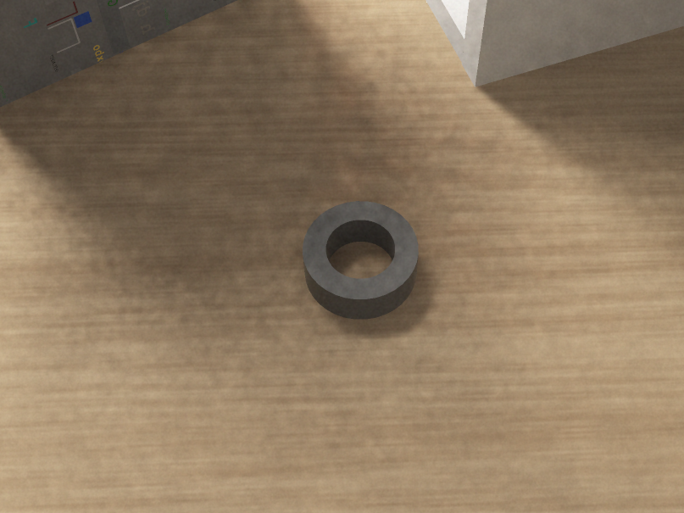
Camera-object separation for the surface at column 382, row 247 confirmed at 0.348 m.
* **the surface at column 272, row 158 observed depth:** 0.371 m
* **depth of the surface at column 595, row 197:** 0.359 m
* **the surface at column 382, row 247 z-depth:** 0.348 m
